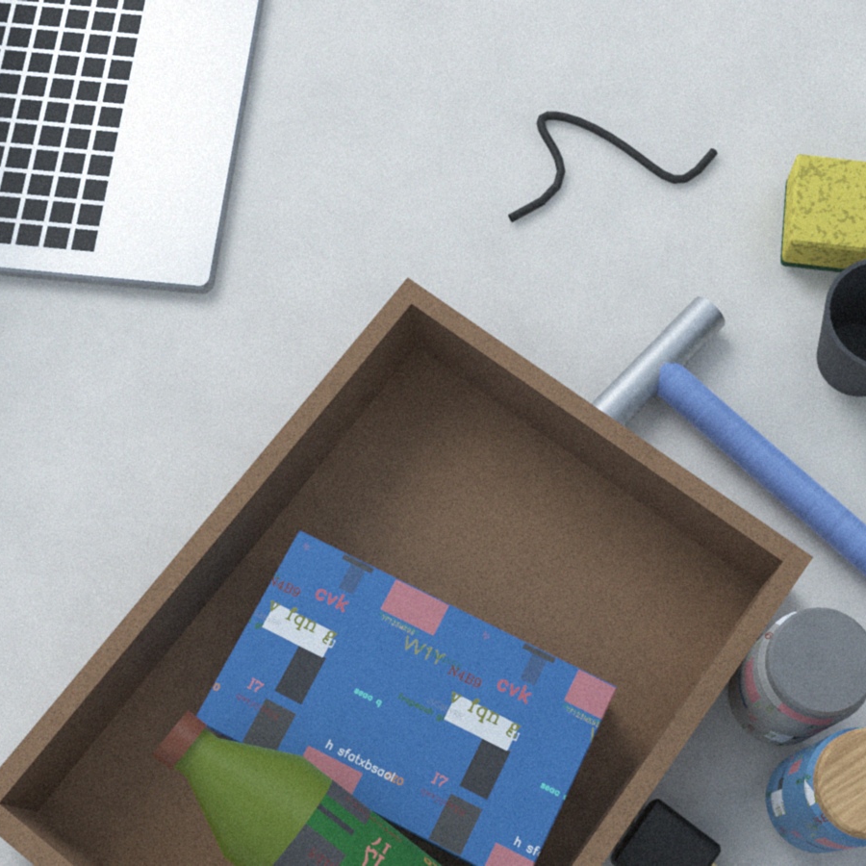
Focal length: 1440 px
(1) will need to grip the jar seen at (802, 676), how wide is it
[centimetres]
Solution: 6.2 cm
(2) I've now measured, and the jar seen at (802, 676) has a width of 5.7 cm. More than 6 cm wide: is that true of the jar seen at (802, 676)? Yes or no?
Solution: no
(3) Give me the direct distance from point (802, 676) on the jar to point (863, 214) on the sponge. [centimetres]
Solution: 31.7 cm
